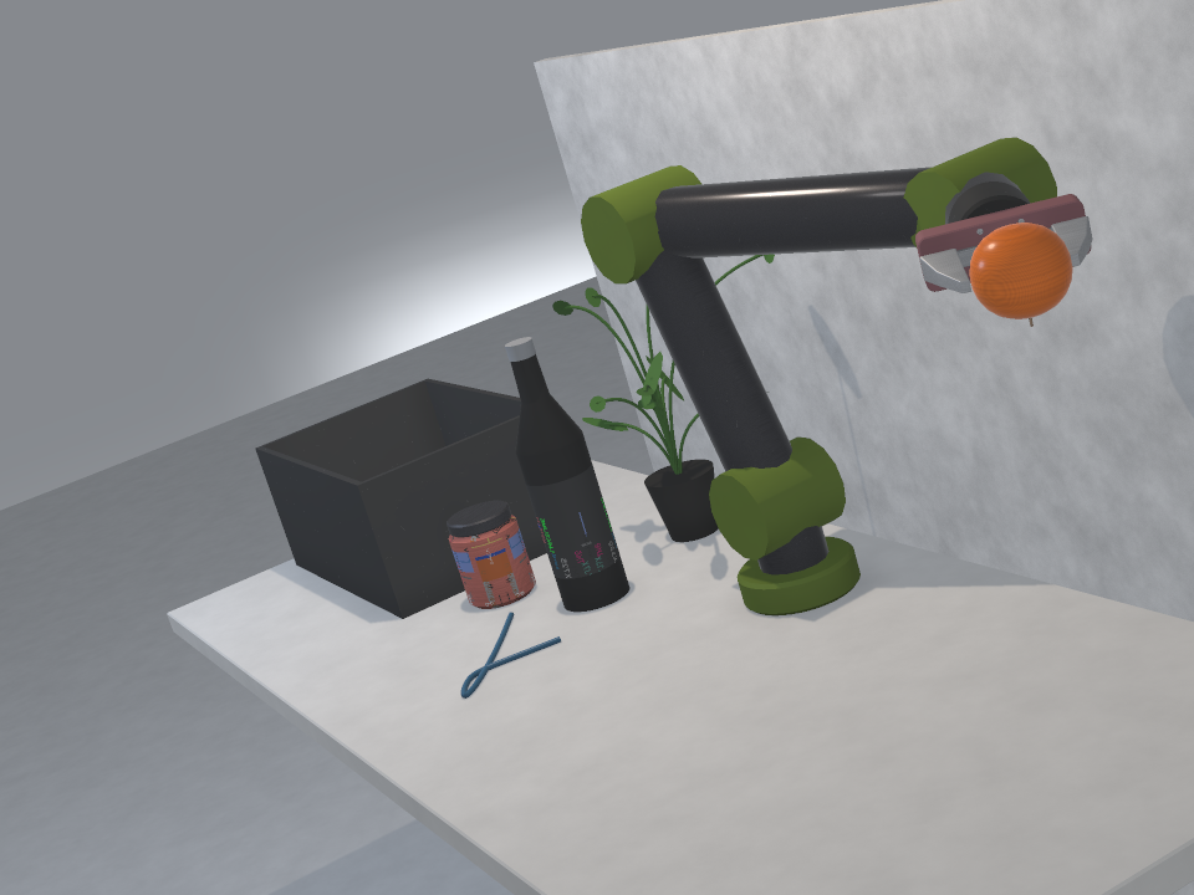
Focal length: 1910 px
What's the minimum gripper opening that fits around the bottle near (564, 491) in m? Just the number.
0.07
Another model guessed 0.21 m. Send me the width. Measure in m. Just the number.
0.07
